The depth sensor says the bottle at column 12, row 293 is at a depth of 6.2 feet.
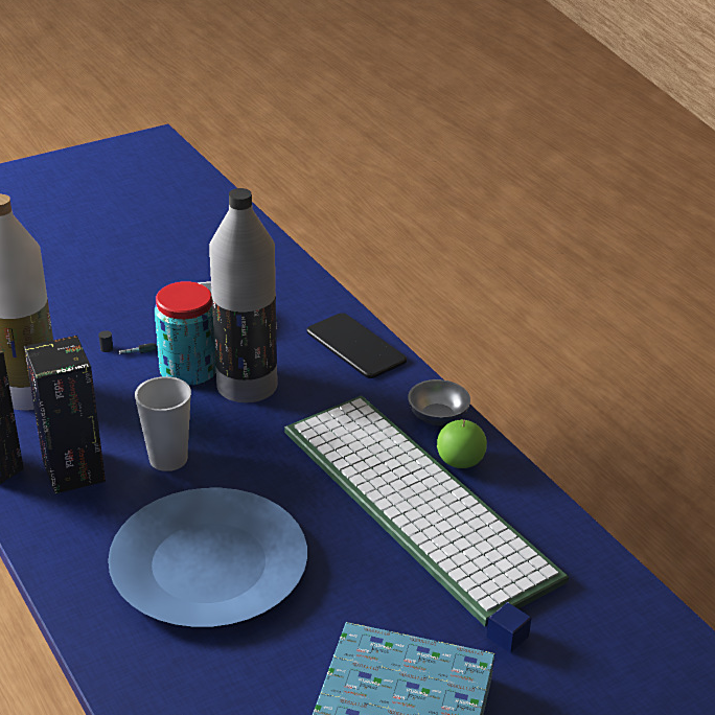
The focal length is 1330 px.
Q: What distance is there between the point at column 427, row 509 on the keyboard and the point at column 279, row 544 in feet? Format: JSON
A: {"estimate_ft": 0.7}
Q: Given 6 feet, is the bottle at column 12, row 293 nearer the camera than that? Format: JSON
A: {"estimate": false}
